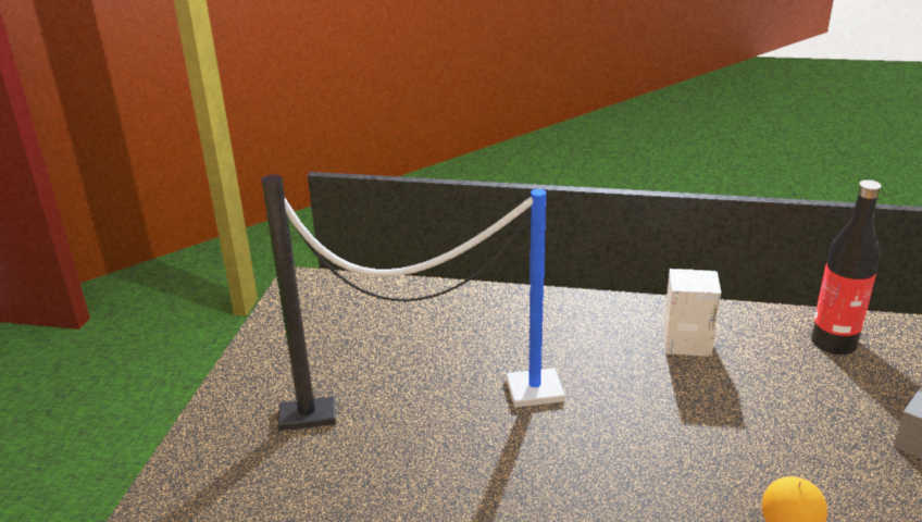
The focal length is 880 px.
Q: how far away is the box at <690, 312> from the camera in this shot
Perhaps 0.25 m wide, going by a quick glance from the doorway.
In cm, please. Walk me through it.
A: True span ≈ 8.5 cm
Opposite edges: (665, 310), (717, 315)
Span in pixels = sqrt((717 - 665)^2 + (315 - 310)^2) = 52 px
Depth = focal length * true span / span in pixels = 880 * 8.5 / 52 = 143.8 cm
